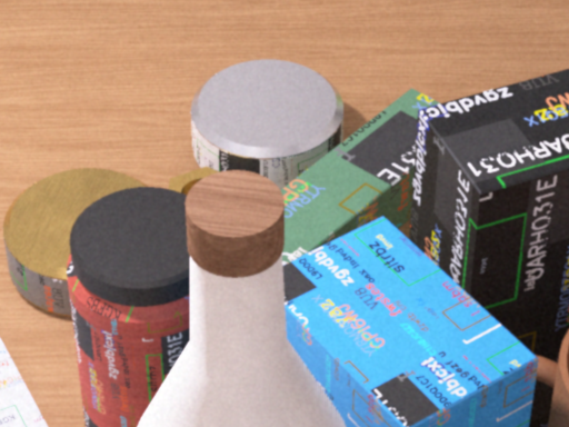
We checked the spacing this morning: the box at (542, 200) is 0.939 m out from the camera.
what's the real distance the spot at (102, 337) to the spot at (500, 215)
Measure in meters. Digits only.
0.224
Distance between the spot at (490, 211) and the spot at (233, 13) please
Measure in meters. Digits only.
0.509
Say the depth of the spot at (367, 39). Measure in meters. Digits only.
1.368
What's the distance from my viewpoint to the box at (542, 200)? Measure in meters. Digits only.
0.939
